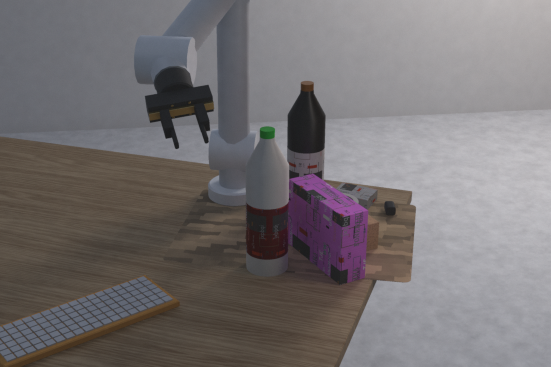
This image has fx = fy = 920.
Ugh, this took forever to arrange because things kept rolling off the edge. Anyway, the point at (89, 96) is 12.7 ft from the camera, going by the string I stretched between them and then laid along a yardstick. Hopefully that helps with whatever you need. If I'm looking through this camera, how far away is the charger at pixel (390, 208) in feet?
6.1
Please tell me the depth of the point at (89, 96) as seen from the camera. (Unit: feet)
12.7
